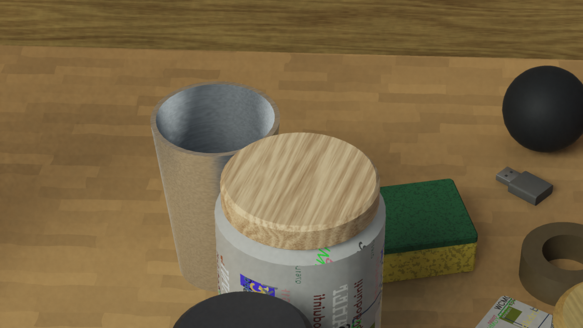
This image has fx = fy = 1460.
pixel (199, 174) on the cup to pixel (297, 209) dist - 11.7 cm.
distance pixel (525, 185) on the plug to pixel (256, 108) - 19.5 cm.
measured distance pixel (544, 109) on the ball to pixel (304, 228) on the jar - 29.8 cm.
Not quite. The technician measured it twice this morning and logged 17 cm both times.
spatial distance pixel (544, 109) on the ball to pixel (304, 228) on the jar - 17 cm.
